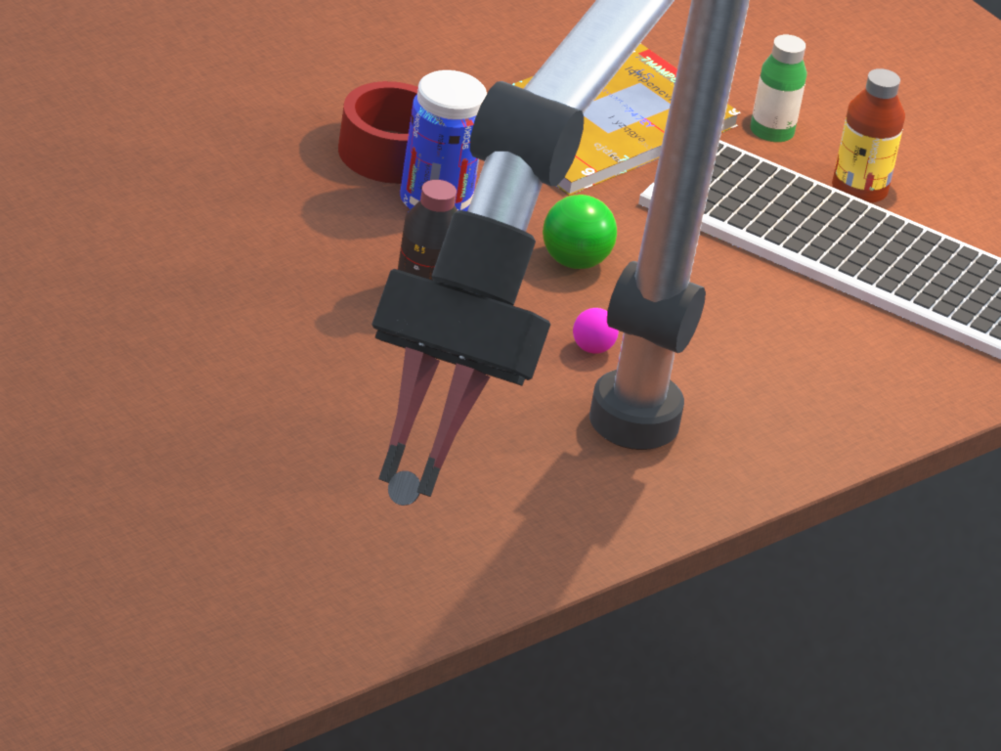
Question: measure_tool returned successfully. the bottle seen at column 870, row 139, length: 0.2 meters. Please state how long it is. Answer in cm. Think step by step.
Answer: Physical size = 20.0 cm (from the question)
There's nothing to calculate: the length is 20.0 cm.
